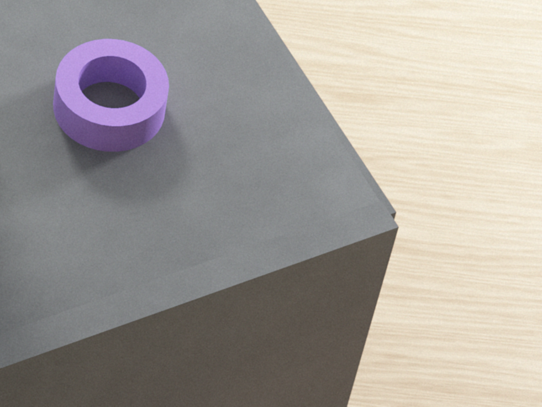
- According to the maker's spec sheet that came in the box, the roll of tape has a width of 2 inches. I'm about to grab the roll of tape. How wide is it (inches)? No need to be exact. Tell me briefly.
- 2 inches wide.
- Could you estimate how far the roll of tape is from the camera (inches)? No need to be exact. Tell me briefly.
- That's 44 inches.
